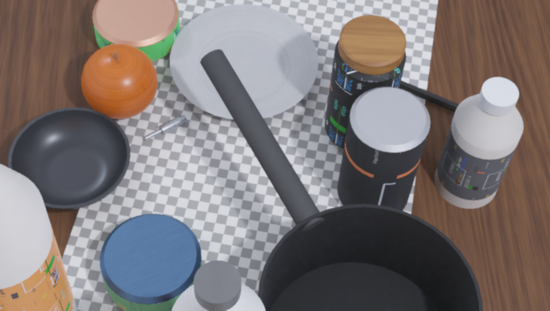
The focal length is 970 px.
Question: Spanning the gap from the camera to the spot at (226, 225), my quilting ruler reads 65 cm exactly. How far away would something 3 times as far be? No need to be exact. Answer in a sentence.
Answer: Going by the figure you gave, it's 195 cm.

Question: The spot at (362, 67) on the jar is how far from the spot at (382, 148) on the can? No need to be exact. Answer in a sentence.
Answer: The 3D distance between the spot at (382, 148) on the can and the spot at (362, 67) on the jar comes to 6 cm.

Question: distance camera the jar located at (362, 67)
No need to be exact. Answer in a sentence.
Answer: The distance from the camera to the jar located at (362, 67) is 61 cm.

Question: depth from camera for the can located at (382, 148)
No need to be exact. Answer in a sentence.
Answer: The can located at (382, 148) has a depth from the camera of 58 cm.

